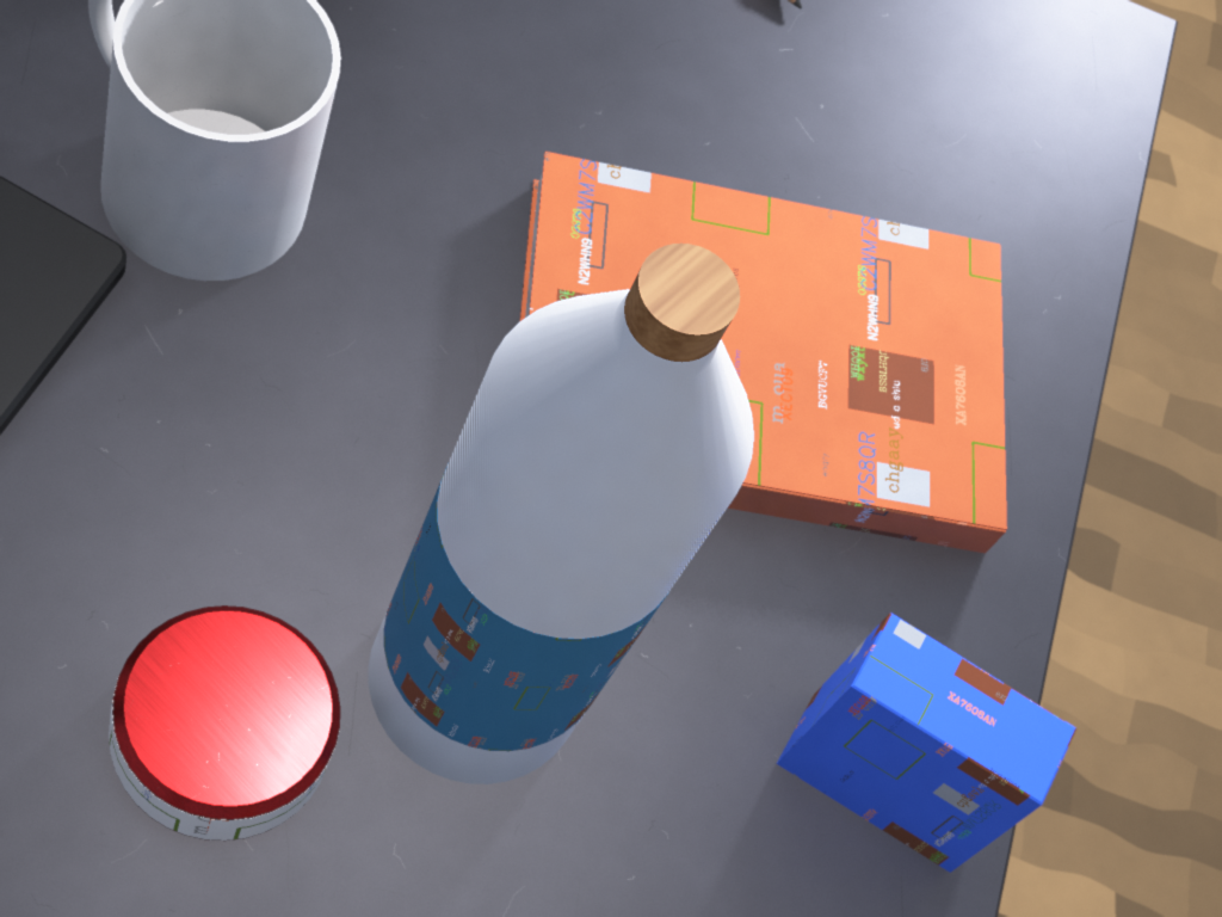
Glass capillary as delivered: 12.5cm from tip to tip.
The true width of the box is 9.9cm.
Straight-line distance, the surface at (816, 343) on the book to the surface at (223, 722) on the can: 32.1cm.
